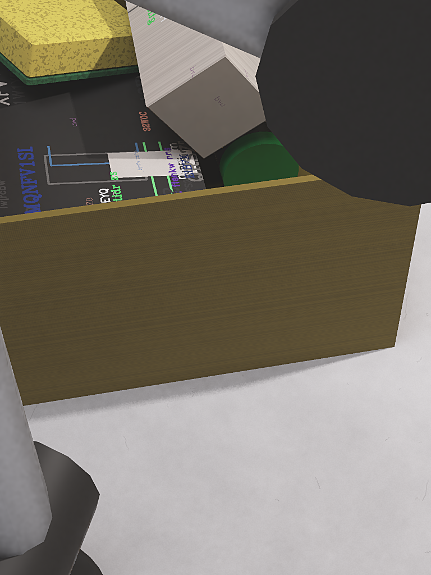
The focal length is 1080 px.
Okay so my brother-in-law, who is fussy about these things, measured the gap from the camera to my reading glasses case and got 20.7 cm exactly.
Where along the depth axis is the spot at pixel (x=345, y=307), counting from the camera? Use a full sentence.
The camera sees the spot at pixel (x=345, y=307) at a depth of 72.5 cm.
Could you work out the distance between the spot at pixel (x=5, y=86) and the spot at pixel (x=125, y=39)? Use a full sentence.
The direct distance between the spot at pixel (x=5, y=86) and the spot at pixel (x=125, y=39) works out to 10.3 cm.
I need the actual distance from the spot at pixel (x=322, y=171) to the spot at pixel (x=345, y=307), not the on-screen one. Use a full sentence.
A straight line from the spot at pixel (x=322, y=171) to the spot at pixel (x=345, y=307) would be 42.6 cm long.
